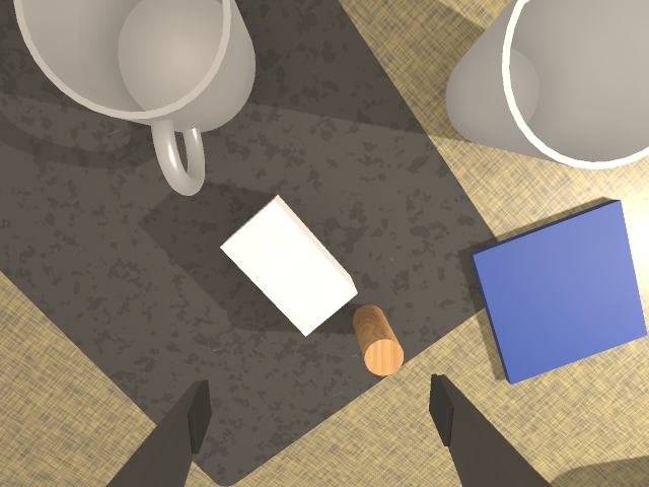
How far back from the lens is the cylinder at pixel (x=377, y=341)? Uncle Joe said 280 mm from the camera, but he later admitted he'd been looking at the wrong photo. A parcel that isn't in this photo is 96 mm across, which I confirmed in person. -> 229 mm
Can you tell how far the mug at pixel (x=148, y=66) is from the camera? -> 239 mm
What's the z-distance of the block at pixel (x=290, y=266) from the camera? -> 237 mm
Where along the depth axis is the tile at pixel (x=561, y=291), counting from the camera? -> 283 mm
